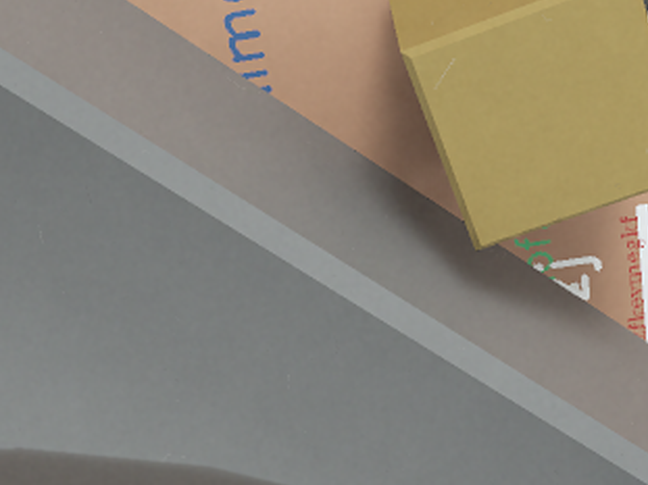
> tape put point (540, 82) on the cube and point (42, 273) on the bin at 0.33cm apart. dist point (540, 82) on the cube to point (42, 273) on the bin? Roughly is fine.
0.33cm can't be right. It looks like about 13cm.
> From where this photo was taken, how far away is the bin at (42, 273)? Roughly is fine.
~28cm.
